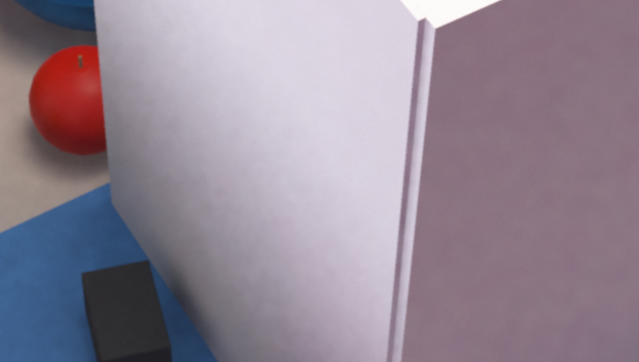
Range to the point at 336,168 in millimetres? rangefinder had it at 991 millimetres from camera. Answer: 991
